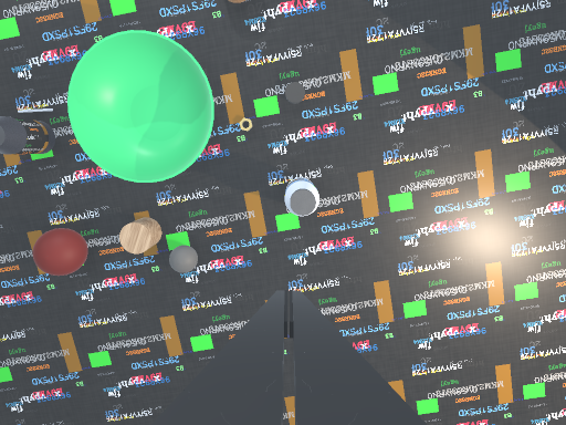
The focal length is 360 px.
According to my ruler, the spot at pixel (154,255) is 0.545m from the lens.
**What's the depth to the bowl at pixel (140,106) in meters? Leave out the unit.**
0.506

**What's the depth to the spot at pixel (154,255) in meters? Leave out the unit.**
0.545

